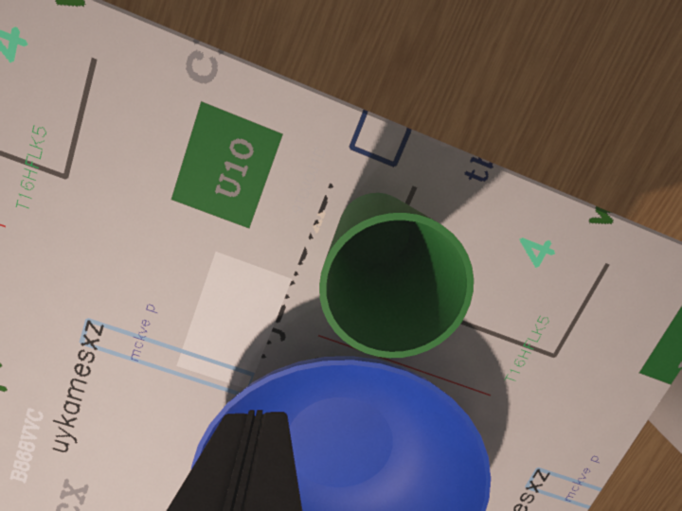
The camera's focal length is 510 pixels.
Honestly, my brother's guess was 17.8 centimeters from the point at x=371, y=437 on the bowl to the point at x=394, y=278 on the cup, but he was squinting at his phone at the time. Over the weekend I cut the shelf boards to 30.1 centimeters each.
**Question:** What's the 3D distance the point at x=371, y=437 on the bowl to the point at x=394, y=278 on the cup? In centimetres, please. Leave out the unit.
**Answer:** 12.9

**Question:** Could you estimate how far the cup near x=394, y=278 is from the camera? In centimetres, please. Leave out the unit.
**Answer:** 29.3

